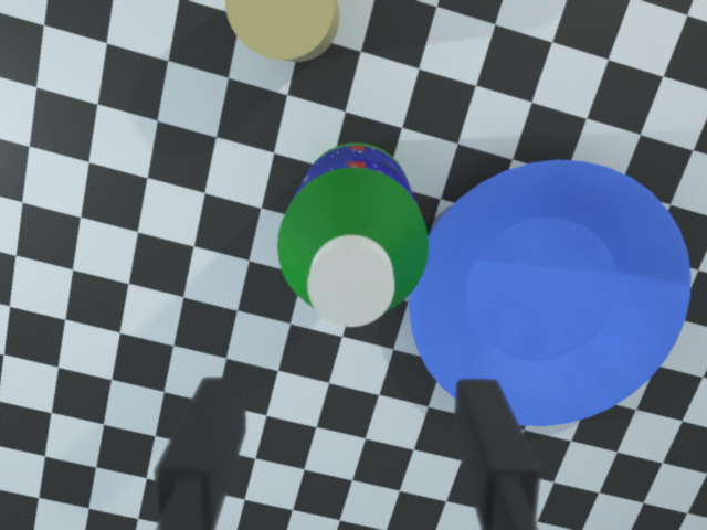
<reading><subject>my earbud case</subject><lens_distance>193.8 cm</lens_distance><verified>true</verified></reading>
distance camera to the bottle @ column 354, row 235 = 22.6 cm.
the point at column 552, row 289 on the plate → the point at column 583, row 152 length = 8.3 cm.
